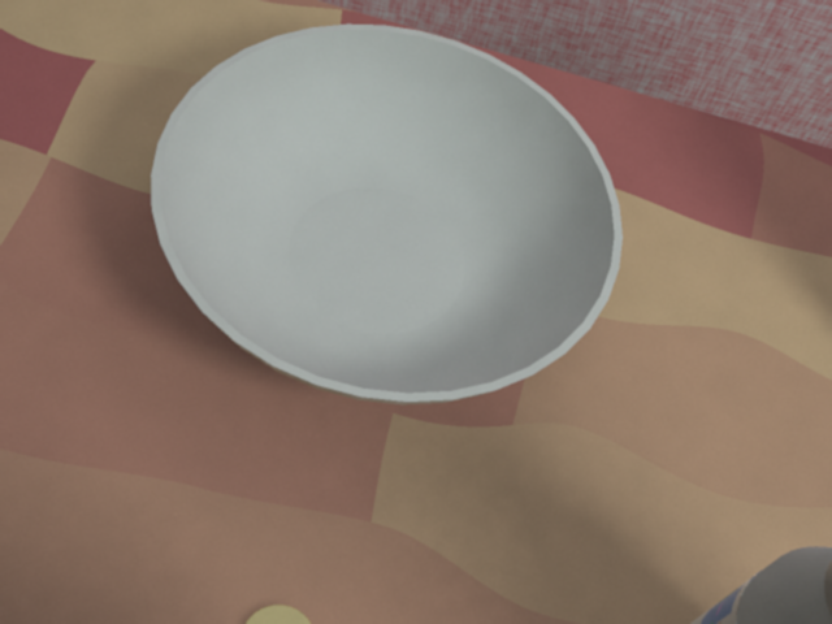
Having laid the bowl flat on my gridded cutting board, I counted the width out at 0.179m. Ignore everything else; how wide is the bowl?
0.179m
